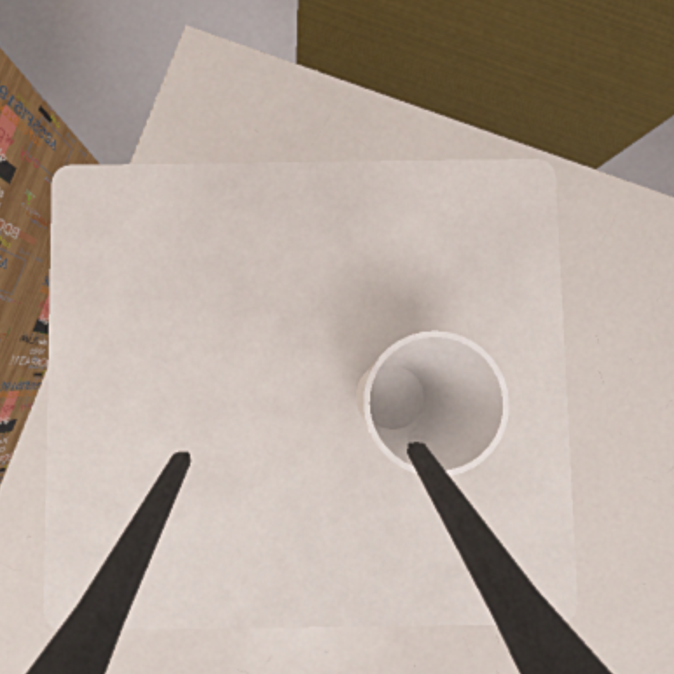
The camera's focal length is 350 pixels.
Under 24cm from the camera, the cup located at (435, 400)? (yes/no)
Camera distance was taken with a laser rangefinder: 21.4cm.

Yes

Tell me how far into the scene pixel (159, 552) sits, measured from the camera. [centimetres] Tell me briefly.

In camera coordinates, pixel (159, 552) has a depth of 19.1cm.

